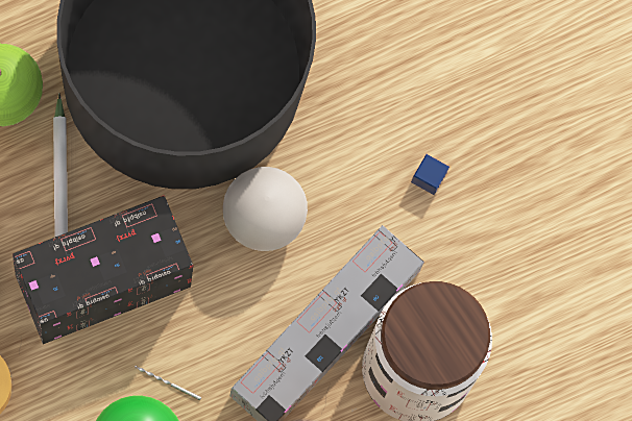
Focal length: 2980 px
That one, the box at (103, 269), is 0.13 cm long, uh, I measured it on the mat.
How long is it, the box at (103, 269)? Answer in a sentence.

That 0.13 cm doesn't fit this picture. I'd estimate 0.13 metres.

